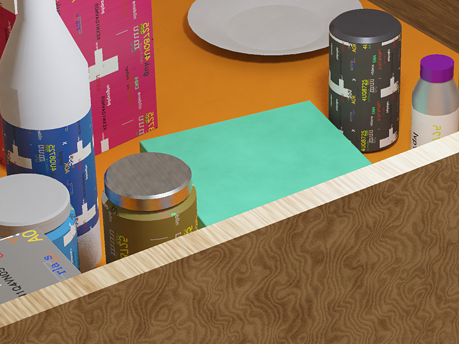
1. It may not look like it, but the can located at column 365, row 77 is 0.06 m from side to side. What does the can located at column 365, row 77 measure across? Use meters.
0.06 m
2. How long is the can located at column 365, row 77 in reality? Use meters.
0.12 m
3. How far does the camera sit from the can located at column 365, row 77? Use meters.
1.57 m
